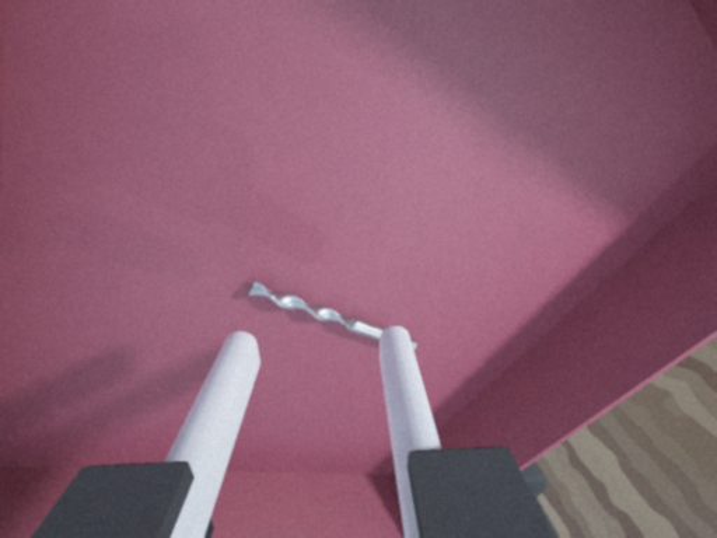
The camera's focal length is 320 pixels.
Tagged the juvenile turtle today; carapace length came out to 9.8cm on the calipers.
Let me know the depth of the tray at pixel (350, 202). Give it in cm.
The camera is 11.7cm from the tray at pixel (350, 202).
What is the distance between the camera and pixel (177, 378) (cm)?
Maybe 15.1cm.
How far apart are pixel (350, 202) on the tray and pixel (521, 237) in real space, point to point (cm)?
My estimate is 8.1cm.
